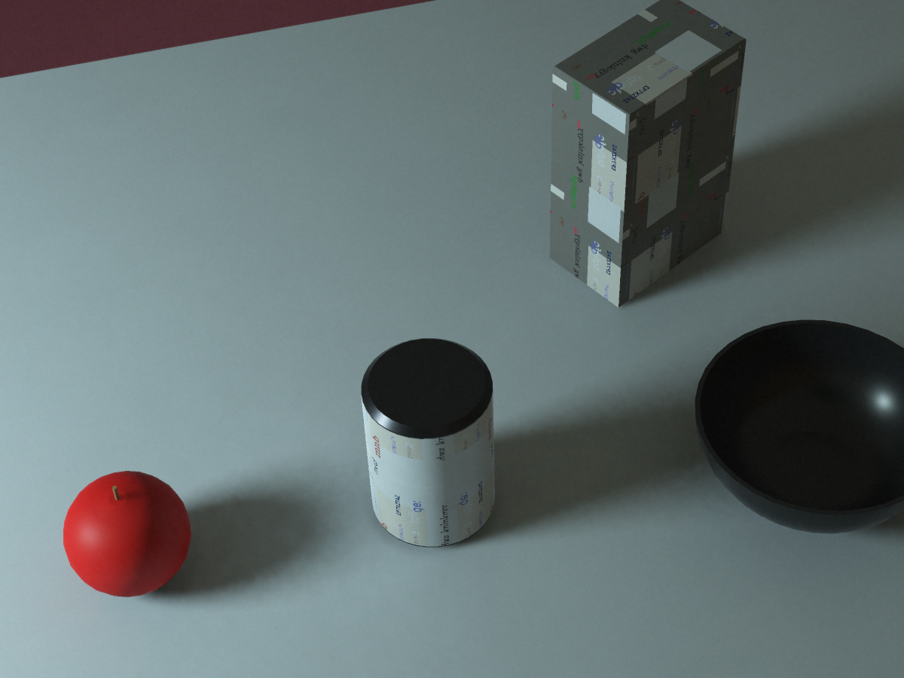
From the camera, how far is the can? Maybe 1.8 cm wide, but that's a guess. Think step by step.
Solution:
Physical size ≈ 7.2 cm
Edges: (366, 445), (493, 440)
Size in pixels = √((493 - 366)² + (445 - 440)²) = 127 px
Focal length ≈ 1770 px
Depth = focal length × physical size / size in pixels = 1770 × 7.2 / 127 = 100.3 cm
